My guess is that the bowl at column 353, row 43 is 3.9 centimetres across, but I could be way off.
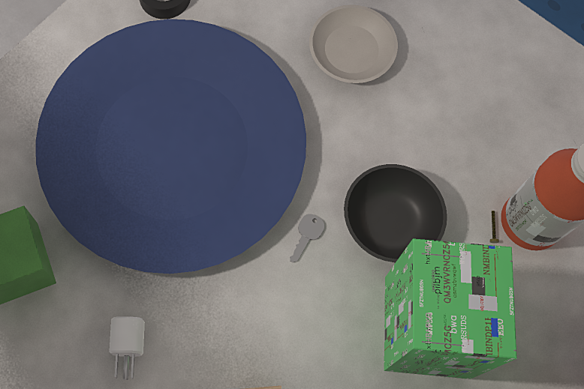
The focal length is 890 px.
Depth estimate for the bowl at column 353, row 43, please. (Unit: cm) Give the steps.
Actual size ≈ 7.8 cm
Opposite edges: (309, 43), (397, 43)
Apparent size = 397 - 309 = 88 px
Depth = focal length * actual size / apparent size = 890 * 7.8 / 88 = 78.9 cm
